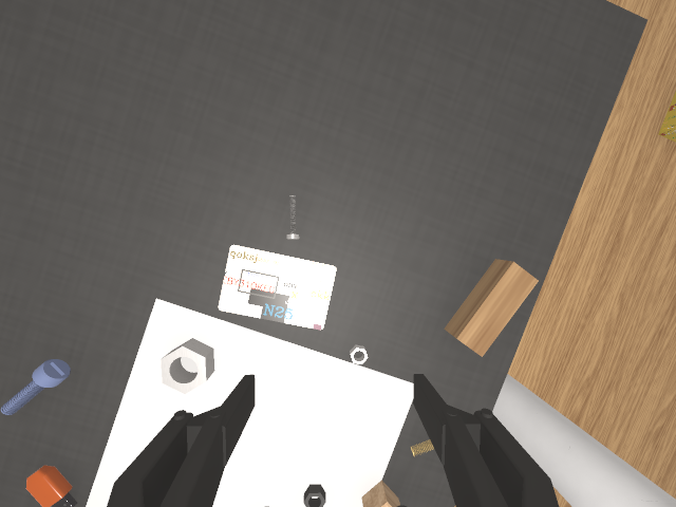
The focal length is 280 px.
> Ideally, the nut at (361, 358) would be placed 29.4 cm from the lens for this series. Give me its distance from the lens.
~23.4 cm.
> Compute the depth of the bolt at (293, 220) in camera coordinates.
~21.9 cm.
